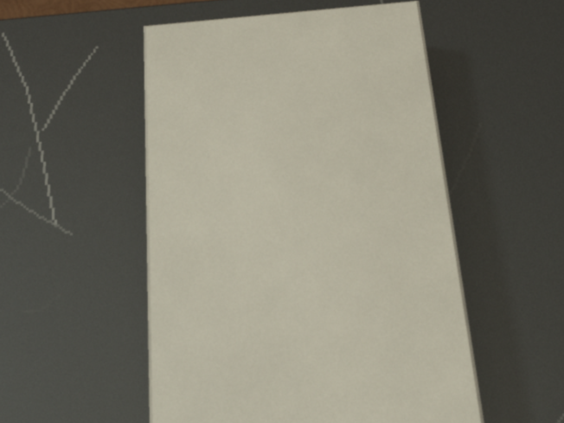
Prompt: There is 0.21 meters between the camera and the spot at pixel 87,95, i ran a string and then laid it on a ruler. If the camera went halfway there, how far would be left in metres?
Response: 0.105

